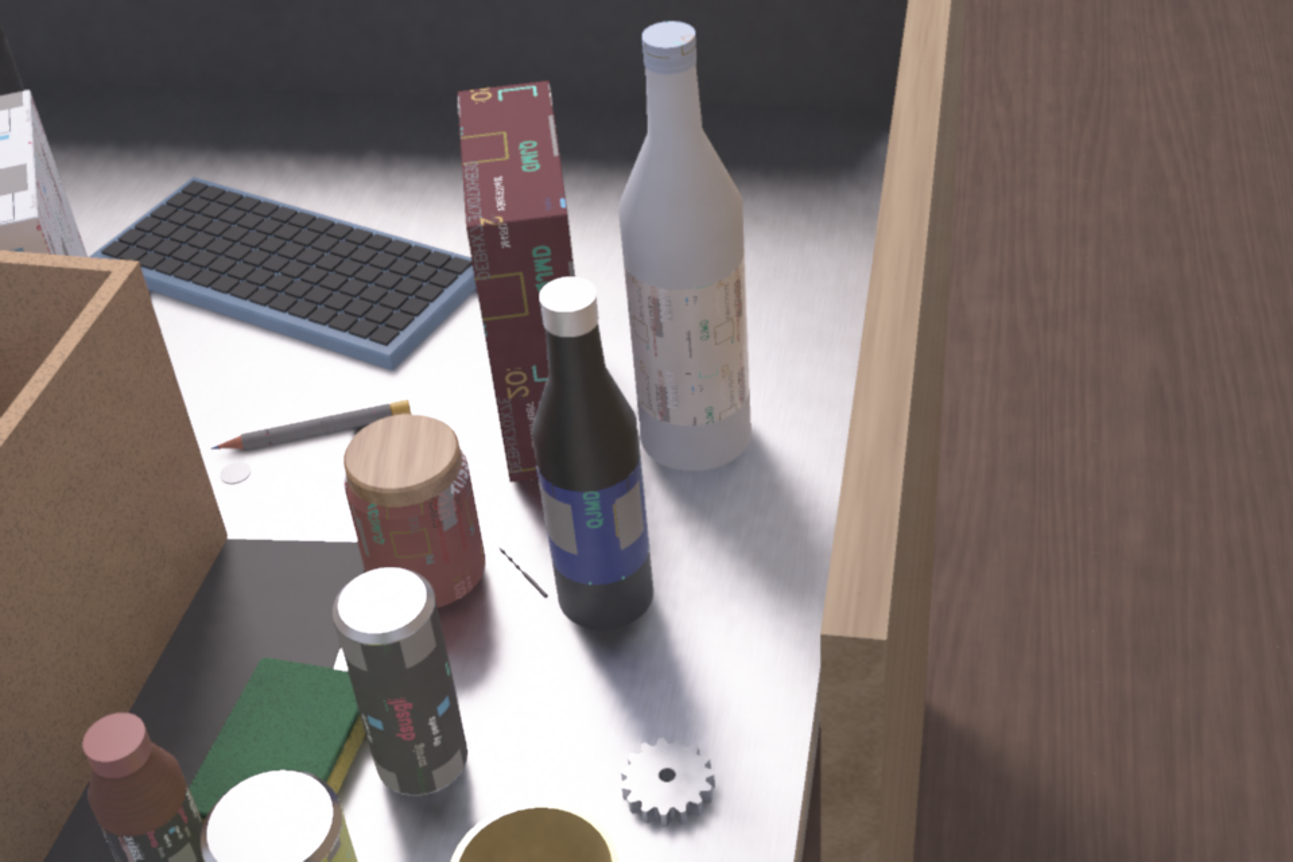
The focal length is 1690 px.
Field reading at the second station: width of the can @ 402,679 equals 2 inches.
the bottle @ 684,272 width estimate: 2.9 inches
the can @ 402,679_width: 2 inches
